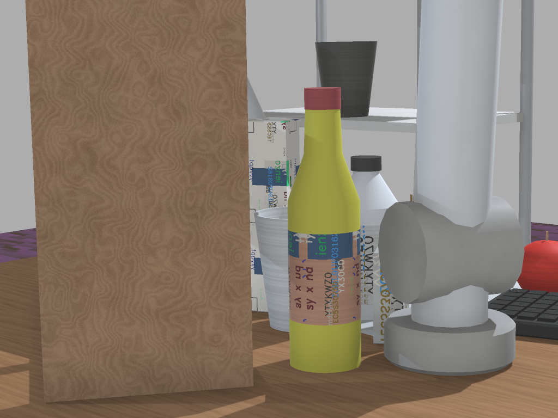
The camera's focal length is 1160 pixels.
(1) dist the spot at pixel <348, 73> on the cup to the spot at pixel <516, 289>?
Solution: 306 millimeters.
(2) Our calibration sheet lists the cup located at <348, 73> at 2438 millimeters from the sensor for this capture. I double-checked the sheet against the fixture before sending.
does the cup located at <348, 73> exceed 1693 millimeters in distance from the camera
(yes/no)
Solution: Yes.
